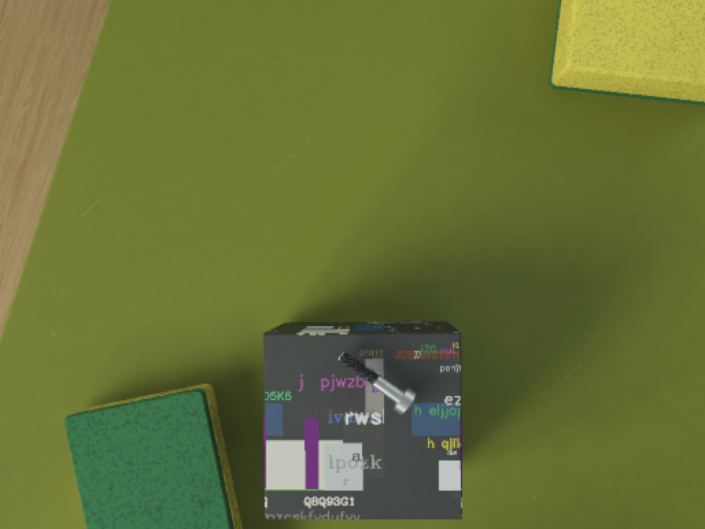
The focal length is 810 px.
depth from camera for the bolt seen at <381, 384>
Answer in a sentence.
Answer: Measured from the camera, the bolt seen at <381, 384> is 13.1 inches away.
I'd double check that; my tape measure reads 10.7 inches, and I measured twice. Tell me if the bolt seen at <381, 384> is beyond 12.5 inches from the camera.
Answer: No
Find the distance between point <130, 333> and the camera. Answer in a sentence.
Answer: Point <130, 333> is at a depth of 13.7 inches.
